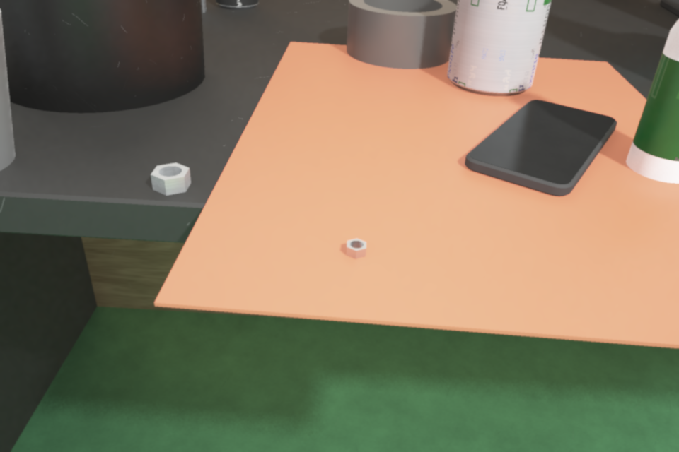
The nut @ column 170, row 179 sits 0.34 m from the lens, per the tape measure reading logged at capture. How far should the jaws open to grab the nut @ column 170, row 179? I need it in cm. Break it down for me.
Distance ≈ 34.0 cm (your figure)
Opposite edges: (152, 182), (190, 176)
Span in pixels = √((190 - 152)² + (182 - 176)²) = 38 px
Focal length ≈ 590 px
Physical span = distance × span in pixels / focal length = 34.0 × 38 / 590 = 2.2 cm
